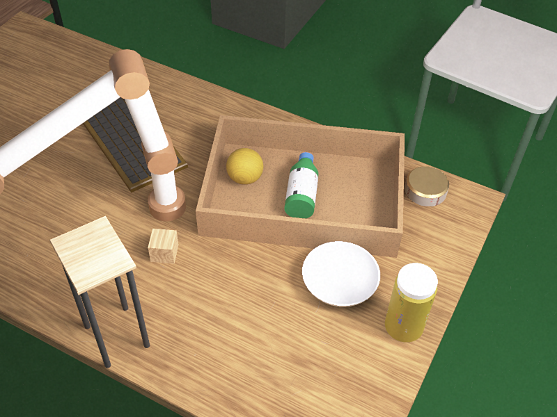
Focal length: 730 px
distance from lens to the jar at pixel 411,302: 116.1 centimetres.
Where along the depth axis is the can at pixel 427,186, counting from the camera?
~144.6 centimetres
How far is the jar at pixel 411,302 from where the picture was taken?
116.1 centimetres
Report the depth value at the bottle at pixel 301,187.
~140.3 centimetres
